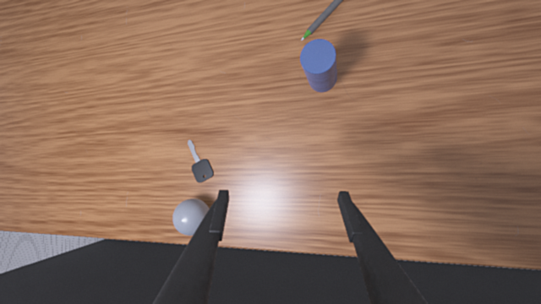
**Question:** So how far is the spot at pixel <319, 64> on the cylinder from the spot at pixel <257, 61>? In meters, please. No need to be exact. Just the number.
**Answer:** 0.11

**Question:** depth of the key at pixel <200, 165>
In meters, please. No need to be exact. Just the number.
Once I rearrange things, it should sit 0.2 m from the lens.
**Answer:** 0.32

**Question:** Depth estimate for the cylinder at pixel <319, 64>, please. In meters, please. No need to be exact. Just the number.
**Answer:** 0.22

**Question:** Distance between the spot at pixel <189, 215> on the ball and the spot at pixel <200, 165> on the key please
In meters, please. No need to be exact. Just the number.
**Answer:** 0.07

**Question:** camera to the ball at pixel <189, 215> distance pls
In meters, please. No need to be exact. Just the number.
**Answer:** 0.28

